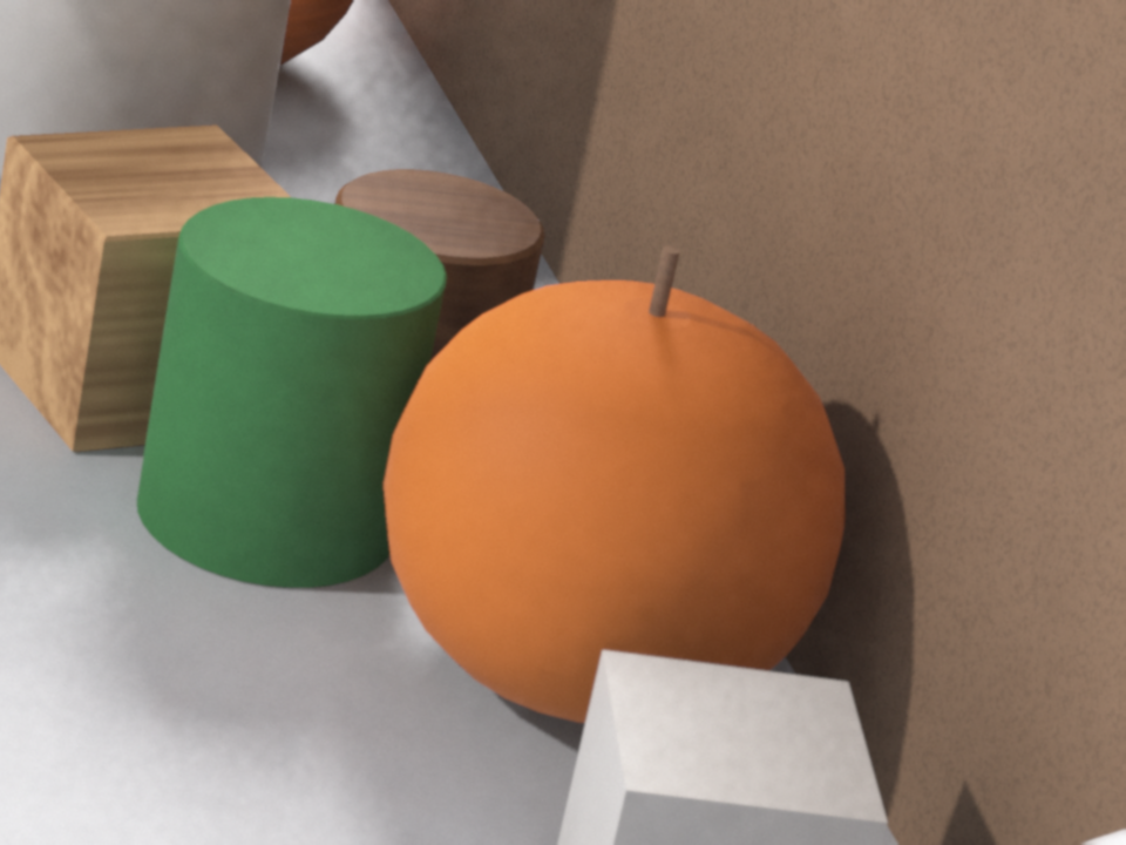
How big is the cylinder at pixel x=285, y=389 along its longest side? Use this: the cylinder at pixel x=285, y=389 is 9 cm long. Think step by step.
Physical size = 9.0 cm (from the question)
There's nothing to calculate: the length is 9.0 cm.
